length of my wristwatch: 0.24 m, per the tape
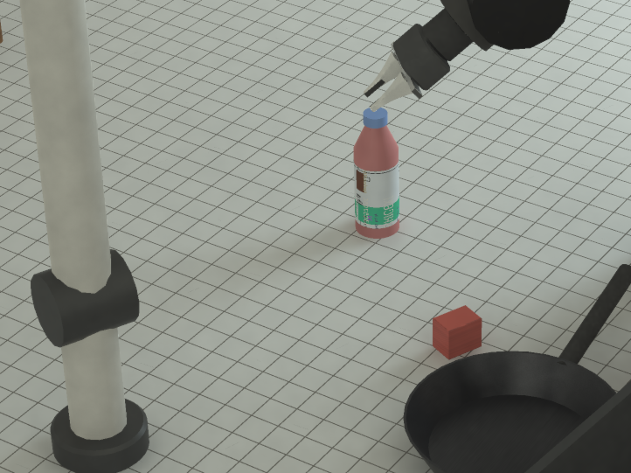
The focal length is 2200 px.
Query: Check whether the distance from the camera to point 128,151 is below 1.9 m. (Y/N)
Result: N
